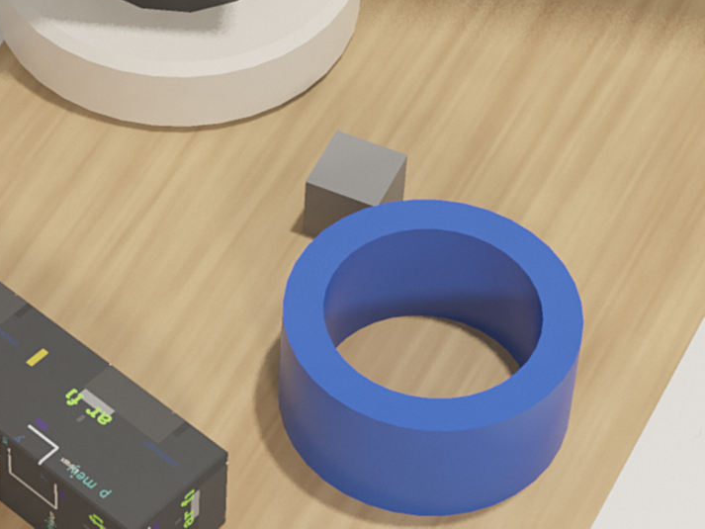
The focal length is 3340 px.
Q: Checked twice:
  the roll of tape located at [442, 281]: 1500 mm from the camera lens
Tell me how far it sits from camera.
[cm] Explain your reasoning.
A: Depth ≈ 150.0 cm (your figure)
So the depth is 150.0 cm.
